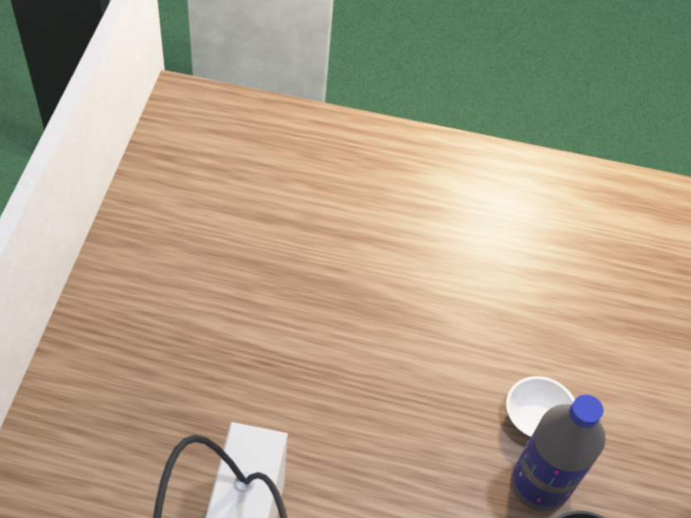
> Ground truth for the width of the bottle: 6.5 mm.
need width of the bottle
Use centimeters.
Roughly 6.5 cm. The 6.5 mm figure must have the wrong number or unit.
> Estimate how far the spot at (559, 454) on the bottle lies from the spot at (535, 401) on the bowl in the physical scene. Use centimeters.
18.6 cm
